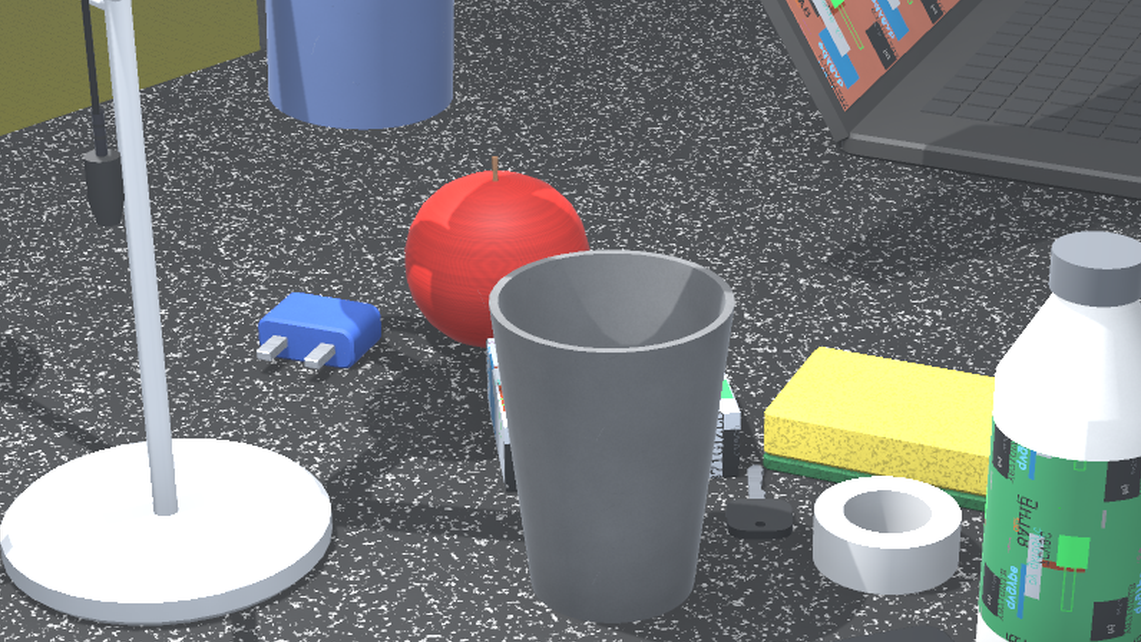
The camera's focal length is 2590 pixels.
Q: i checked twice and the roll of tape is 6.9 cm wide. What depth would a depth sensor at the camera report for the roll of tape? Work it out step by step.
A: True size = 6.9 cm (given)
Edge pixels: (813, 530), (959, 540)
Size in the image = √((959 − 813)² + (540 − 530)²) = 146 px
Distance = focal length × true size / size in the image = 2590 × 6.9 / 146 = 122.4 cm
